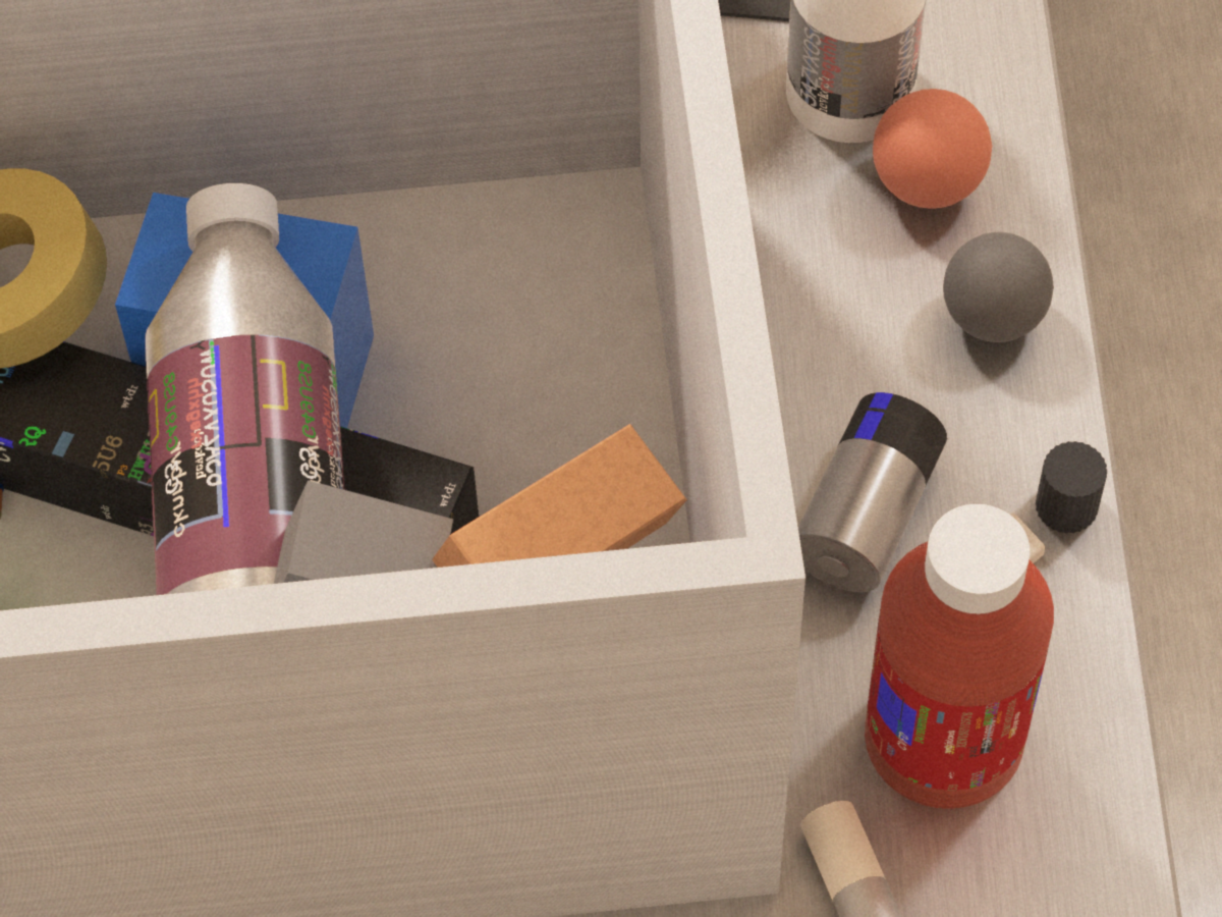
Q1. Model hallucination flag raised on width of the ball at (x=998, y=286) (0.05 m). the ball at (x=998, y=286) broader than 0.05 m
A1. No.

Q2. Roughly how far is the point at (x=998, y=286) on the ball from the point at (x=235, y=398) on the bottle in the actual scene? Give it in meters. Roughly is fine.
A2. Measured in 3D, the distance from the point at (x=998, y=286) on the ball to the point at (x=235, y=398) on the bottle is 0.28 m.

